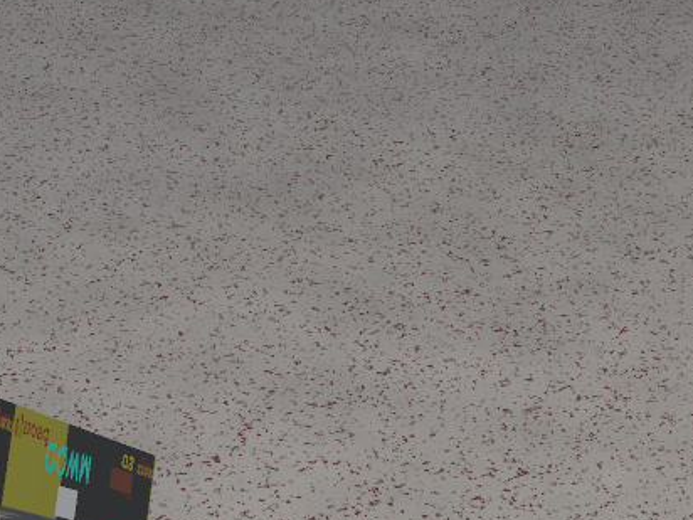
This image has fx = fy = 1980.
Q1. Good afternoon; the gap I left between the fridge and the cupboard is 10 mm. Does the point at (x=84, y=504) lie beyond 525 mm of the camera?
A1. Yes.

